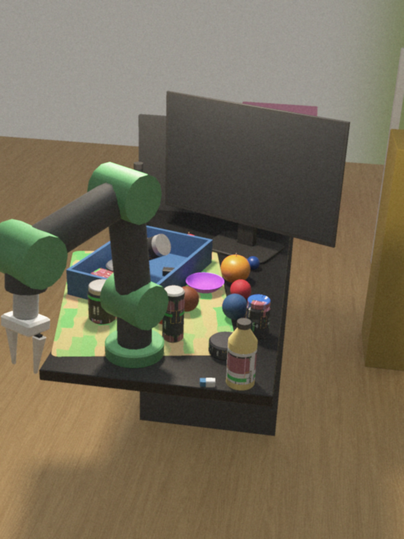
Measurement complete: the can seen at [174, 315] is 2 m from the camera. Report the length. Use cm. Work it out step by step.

Depth = 200.0 cm (as stated)
Opposite edges: (172, 342), (174, 286)
Apparent span = √((174 − 172)² + (342 − 286)²) = 56 px
Focal length ≈ 740 px
True span = depth × apparent span / focal length = 200.0 × 56 / 740 = 15.1 cm
